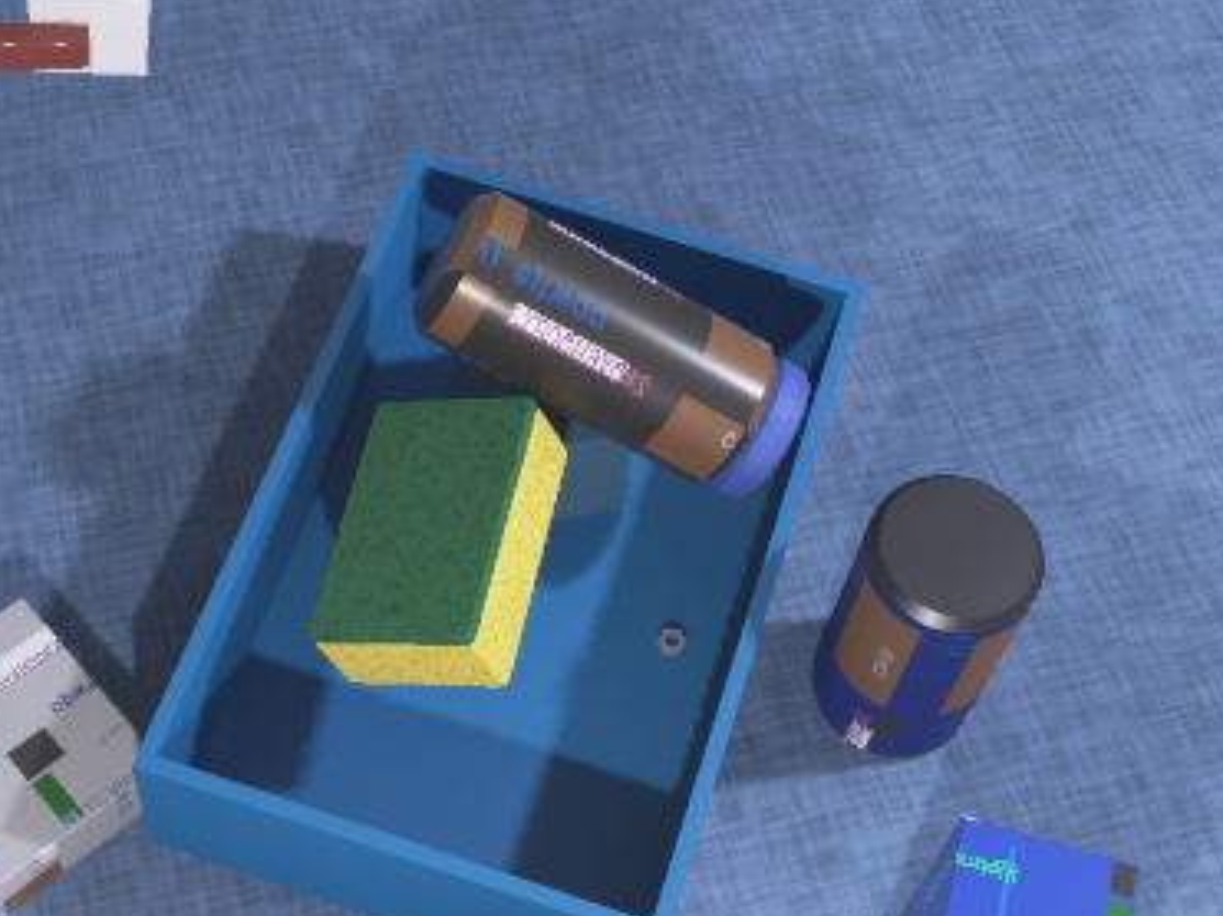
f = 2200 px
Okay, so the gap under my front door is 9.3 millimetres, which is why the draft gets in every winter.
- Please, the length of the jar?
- 153 millimetres.
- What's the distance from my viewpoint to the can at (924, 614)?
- 789 millimetres.
